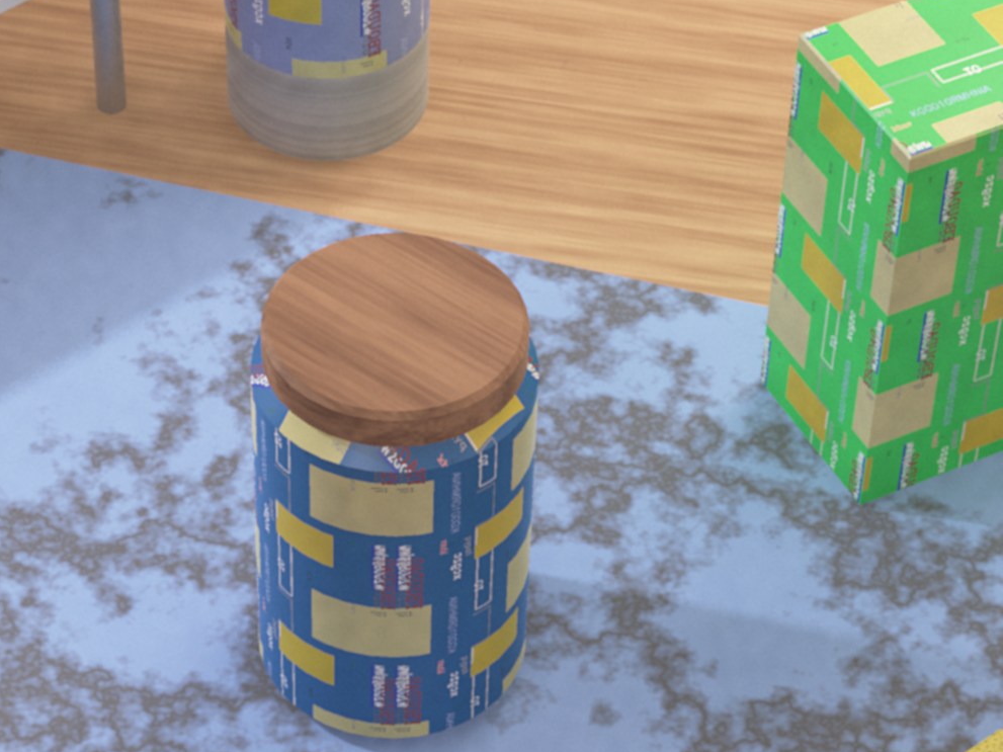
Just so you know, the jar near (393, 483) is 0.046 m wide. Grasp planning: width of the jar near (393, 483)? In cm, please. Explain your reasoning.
Real span = 4.6 cm (from the question)
There's nothing to calculate: the width is 4.6 cm.
